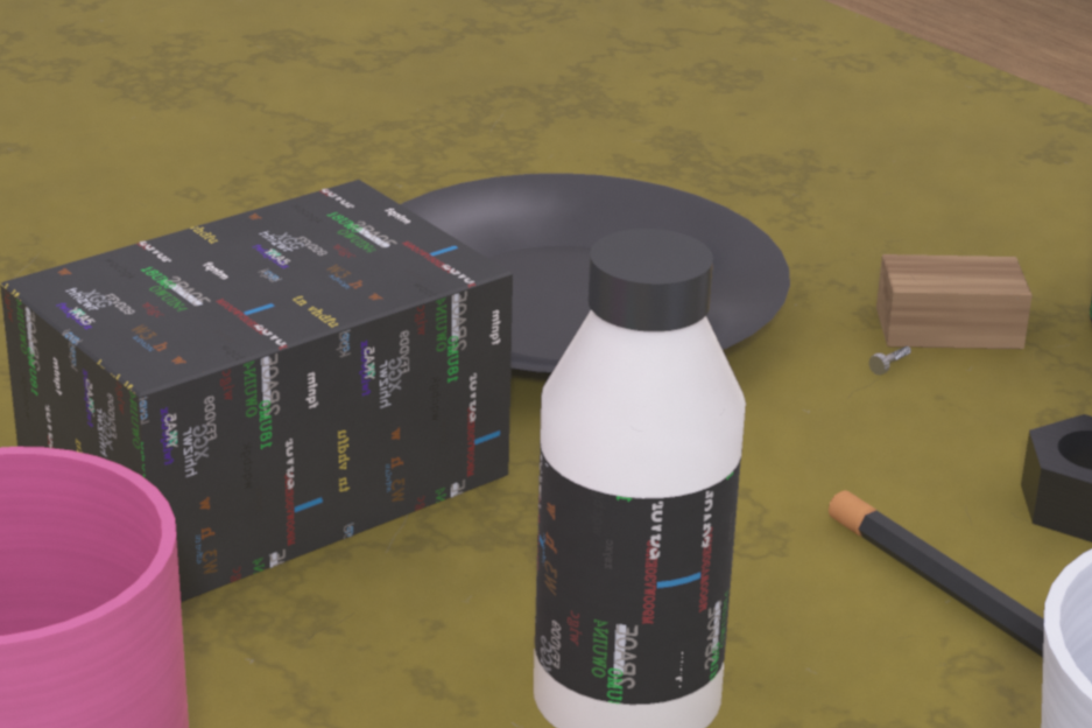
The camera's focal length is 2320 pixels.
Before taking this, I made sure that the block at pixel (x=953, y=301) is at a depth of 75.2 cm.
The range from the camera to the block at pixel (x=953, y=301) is 75.2 cm.
